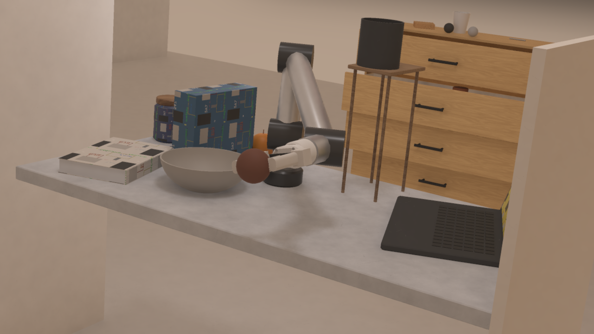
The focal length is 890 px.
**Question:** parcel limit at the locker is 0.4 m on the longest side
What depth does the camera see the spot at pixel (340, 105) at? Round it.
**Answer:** Approximately 6.2 m.

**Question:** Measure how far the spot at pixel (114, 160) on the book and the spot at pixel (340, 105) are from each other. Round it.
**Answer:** It comes to 4.4 m.

